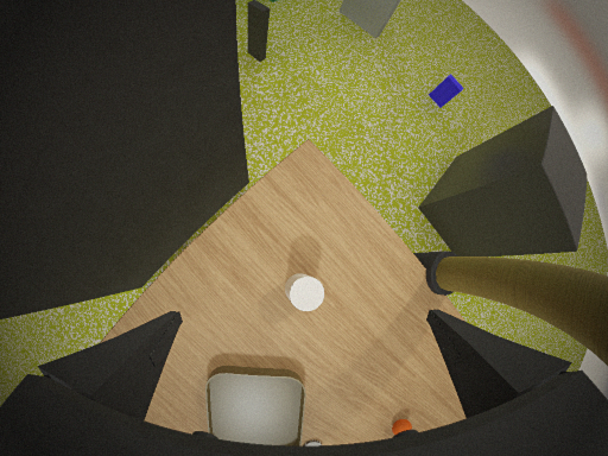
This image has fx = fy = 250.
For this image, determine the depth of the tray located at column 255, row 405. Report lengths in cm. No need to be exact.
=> About 37 cm from the camera.
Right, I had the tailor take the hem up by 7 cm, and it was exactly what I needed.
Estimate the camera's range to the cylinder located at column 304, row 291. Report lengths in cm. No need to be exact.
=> Somewhere near 34 cm.
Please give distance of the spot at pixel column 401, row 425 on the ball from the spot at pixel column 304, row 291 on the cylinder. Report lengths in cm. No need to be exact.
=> 37 cm or so.
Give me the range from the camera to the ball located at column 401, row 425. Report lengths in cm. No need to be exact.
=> I'd estimate 38 cm.
